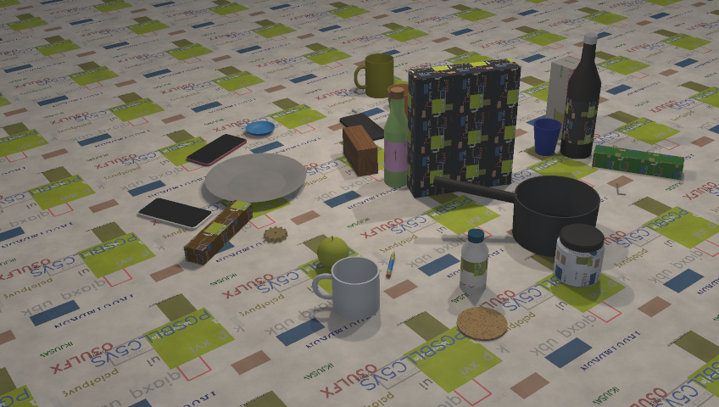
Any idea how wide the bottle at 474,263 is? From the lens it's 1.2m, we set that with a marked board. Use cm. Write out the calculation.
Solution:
Distance = 120.0 cm (as stated)
Edge pixels: (460, 260), (487, 262)
Size in the image = √((487 − 460)² + (262 − 260)²) = 27 px
Focal length ≈ 800 px
Actual size = distance × size in the image ÷ focal length = 120.0 × 27 ÷ 800 = 4.0 cm
